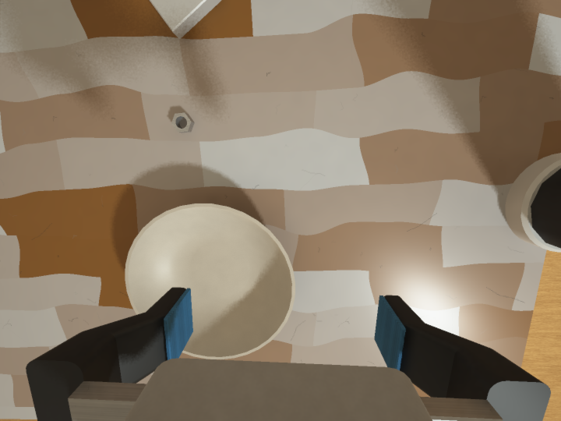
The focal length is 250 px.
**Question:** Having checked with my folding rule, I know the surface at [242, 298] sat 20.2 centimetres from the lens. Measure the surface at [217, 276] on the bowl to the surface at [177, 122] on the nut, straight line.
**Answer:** 11.8 centimetres

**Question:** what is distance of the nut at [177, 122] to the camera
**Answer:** 17.2 centimetres

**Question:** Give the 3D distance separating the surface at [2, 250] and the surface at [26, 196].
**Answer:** 5.5 centimetres

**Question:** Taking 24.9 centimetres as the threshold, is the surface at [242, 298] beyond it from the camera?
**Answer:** no

